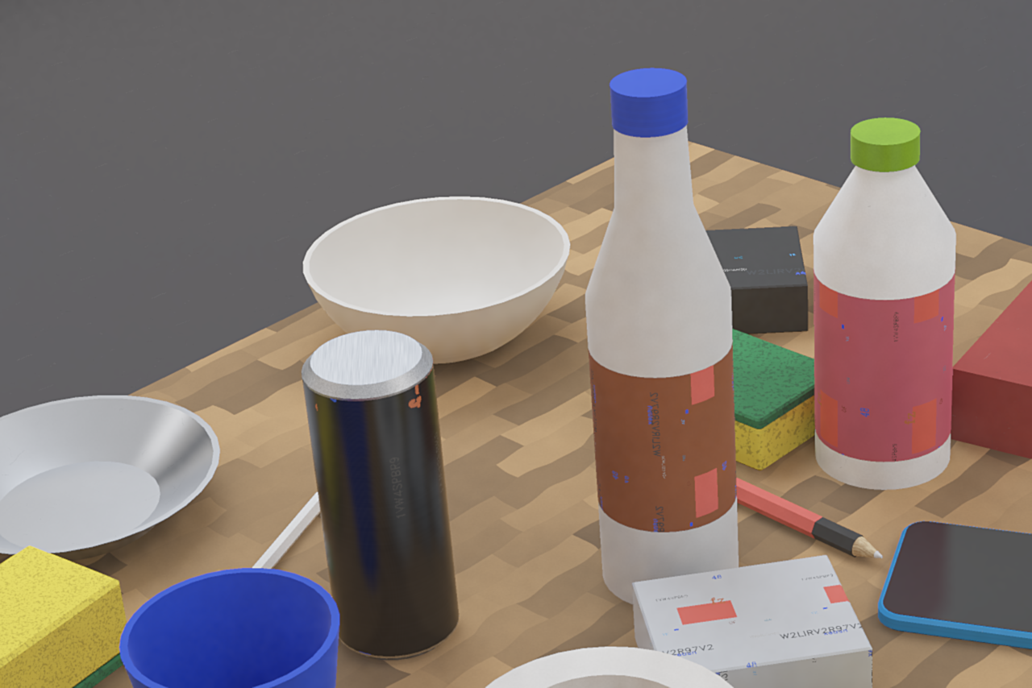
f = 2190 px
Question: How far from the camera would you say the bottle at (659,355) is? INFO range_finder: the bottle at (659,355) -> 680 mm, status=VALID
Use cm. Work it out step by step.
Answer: Distance = 68.0 cm, as given
No estimate is needed, so the answer is 68.0 cm.
